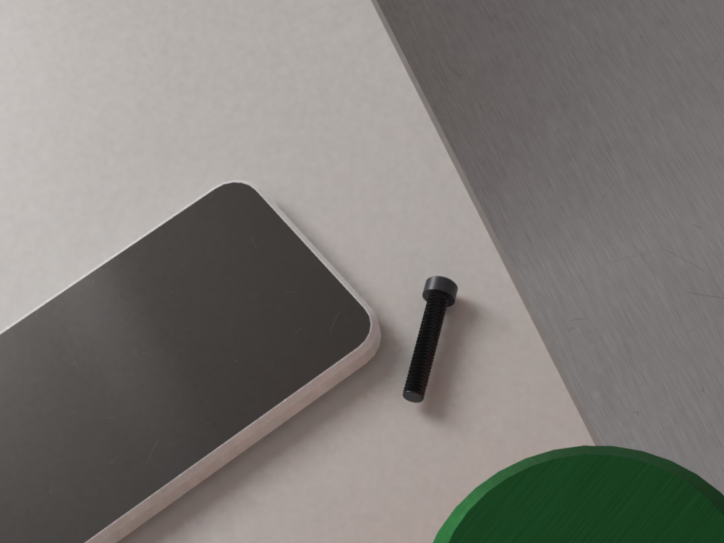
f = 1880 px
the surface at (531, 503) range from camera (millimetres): 356
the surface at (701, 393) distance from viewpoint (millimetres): 1550
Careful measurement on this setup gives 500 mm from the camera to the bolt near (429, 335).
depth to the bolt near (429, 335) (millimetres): 500
